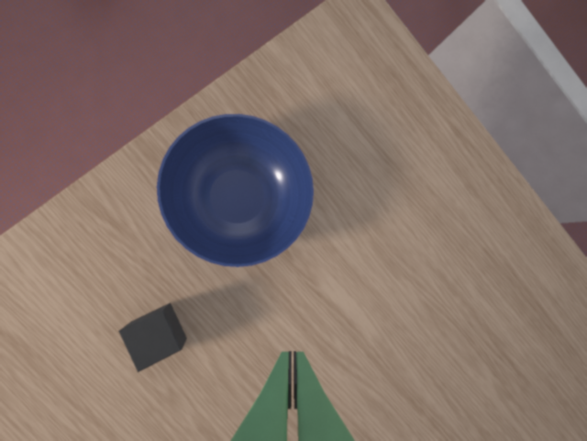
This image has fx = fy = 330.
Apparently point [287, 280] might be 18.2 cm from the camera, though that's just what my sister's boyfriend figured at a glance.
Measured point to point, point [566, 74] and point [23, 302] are 144.8 cm apart.
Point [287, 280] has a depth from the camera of 40.8 cm.
